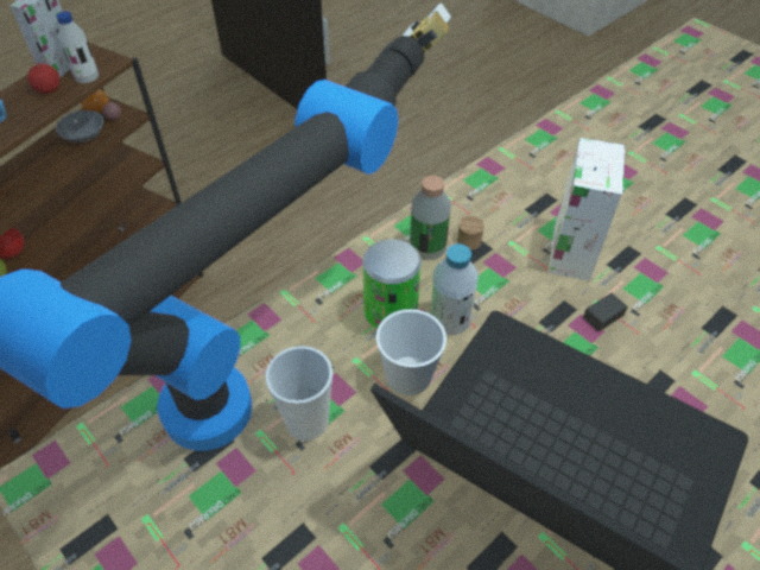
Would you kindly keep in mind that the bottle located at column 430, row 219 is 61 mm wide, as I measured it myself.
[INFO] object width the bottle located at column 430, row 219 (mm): 61
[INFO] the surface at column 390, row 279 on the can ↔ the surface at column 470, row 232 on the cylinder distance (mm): 243
